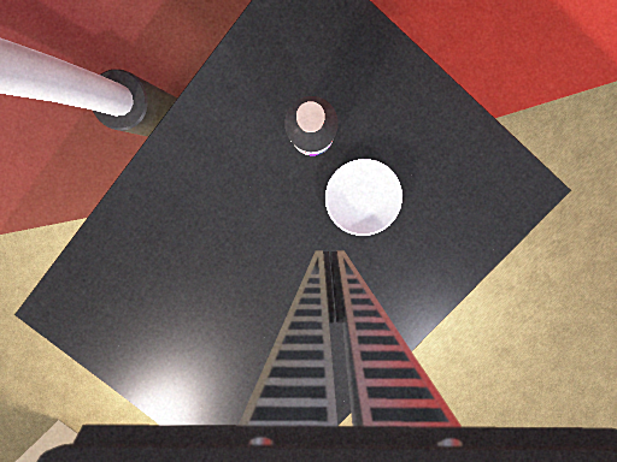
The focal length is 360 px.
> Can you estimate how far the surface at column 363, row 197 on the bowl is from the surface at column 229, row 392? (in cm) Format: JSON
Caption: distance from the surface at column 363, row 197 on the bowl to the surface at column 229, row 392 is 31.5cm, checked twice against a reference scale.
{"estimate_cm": 31.5}
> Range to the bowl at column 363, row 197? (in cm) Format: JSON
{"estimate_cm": 43.1}
